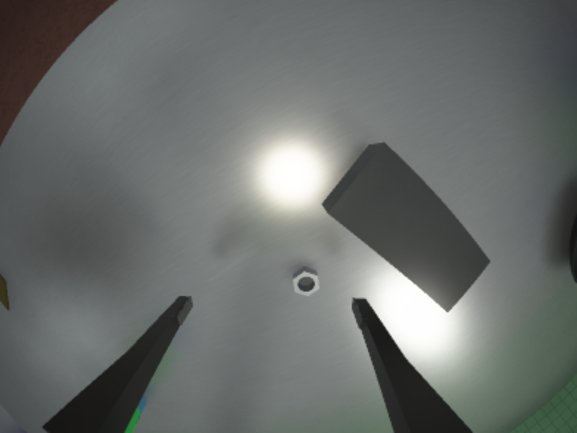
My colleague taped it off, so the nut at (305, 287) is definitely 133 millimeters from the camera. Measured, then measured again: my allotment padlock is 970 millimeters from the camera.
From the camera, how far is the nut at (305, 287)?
133 millimeters.

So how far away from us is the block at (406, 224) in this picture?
Depth: 105 millimeters.

